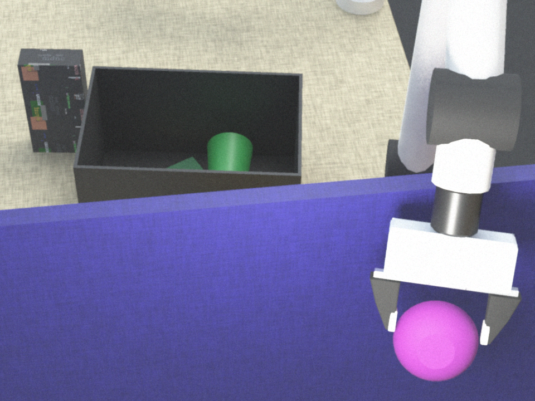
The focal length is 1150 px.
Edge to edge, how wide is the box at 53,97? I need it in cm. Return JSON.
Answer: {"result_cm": 8.9}
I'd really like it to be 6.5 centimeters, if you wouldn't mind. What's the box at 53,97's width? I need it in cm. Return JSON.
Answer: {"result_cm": 8.9}
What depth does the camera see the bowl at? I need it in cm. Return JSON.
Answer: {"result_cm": 108}
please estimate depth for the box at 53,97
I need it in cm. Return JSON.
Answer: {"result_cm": 167.8}
